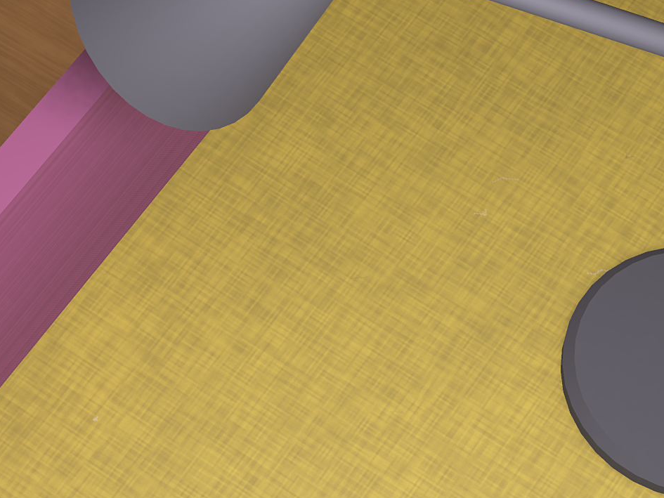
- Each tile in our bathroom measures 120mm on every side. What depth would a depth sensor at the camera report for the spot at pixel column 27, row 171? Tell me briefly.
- Maybe 985mm.
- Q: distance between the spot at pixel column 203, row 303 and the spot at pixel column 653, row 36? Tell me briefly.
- Roughly 334mm in a straight line.
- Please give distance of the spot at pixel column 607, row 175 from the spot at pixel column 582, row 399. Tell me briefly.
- ~132mm
